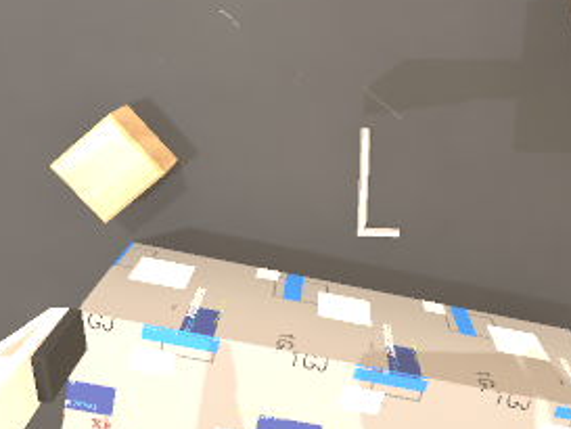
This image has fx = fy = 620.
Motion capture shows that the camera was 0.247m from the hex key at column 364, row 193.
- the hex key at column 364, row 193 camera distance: 0.247m
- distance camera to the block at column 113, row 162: 0.231m
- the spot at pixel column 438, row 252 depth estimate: 0.257m
